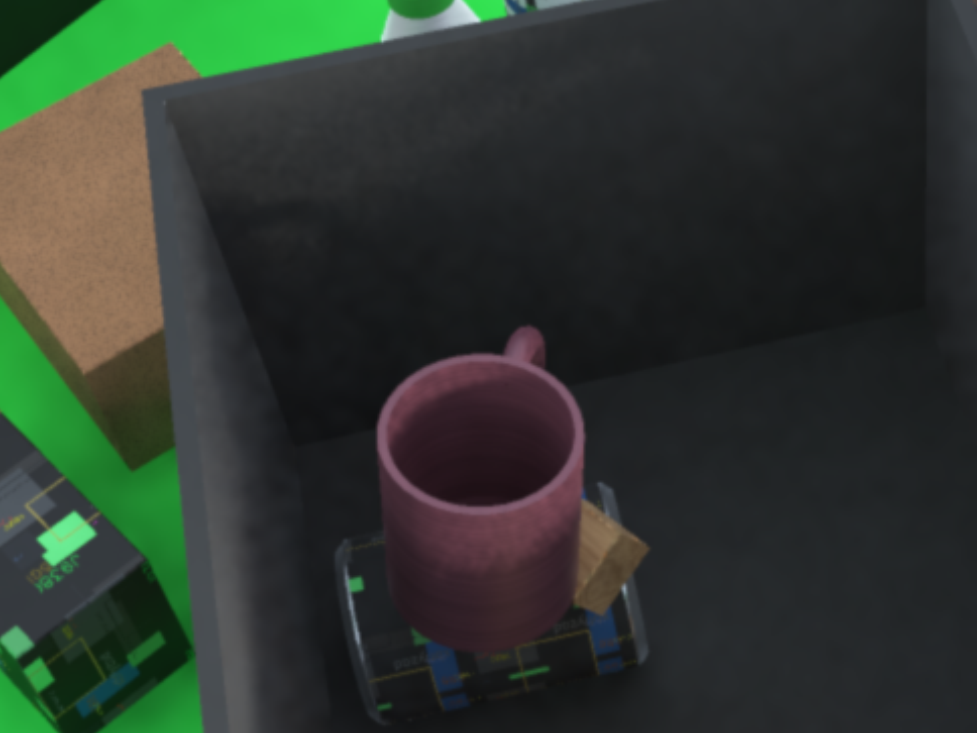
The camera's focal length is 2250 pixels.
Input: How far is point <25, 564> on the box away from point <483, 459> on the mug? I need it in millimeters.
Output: I get 198 mm.
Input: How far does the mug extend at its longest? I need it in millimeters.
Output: Maybe 102 mm.
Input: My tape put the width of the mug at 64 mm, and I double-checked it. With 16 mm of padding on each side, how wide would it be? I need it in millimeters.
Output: It works out to 96 mm.
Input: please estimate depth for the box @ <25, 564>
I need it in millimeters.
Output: 863 mm.
